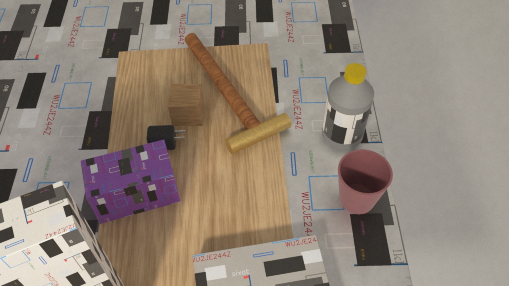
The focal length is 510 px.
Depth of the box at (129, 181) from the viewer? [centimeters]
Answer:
Approx. 70.9 centimetres.
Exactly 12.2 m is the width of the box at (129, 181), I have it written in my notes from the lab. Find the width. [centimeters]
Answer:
Roughly 12.2 centimetres. The 12.2 m figure must have the wrong number or unit.
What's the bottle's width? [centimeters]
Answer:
Approx. 6.6 centimetres.
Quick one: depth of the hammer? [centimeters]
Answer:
Approx. 86 centimetres.
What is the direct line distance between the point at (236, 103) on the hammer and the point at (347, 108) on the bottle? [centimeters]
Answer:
Approx. 20 centimetres.
